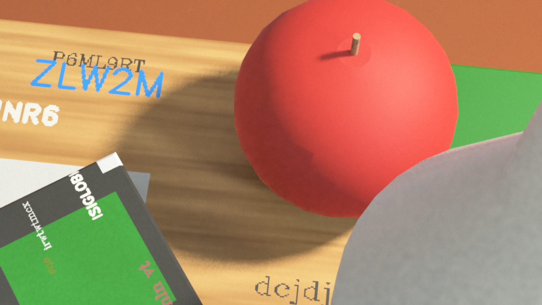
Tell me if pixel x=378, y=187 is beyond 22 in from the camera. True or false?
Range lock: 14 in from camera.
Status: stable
false
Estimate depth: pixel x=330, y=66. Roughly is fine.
14 in
